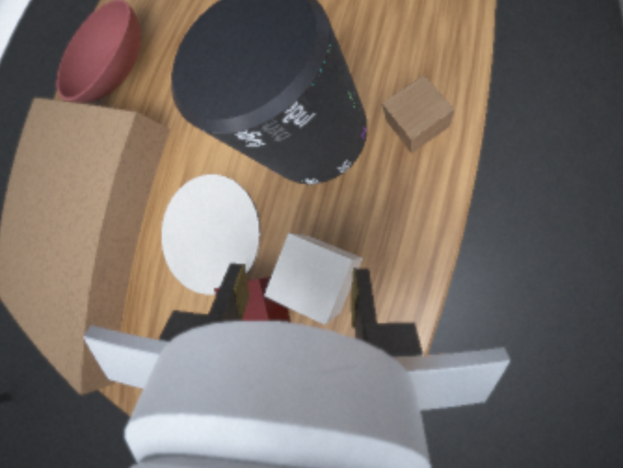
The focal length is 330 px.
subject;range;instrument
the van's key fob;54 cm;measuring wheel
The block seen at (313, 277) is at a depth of 18 cm.
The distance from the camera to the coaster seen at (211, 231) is 24 cm.
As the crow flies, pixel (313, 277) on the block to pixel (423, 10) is 21 cm.
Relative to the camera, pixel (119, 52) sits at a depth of 23 cm.
